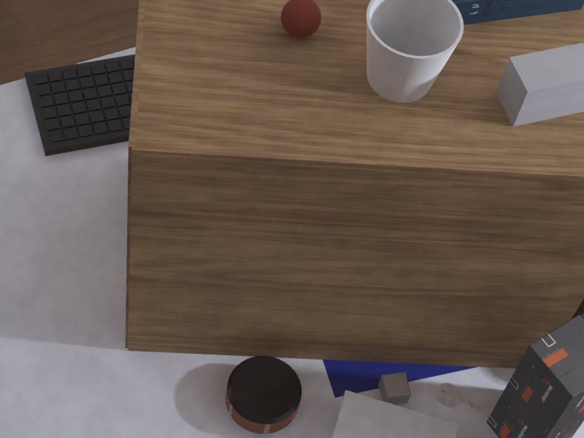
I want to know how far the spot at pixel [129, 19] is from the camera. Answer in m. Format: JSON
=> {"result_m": 2.72}
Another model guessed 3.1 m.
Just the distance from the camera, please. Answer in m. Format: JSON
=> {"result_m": 2.72}
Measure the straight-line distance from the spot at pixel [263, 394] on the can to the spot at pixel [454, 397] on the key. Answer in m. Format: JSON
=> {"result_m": 0.23}
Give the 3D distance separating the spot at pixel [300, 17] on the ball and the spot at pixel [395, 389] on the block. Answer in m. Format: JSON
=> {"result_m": 0.47}
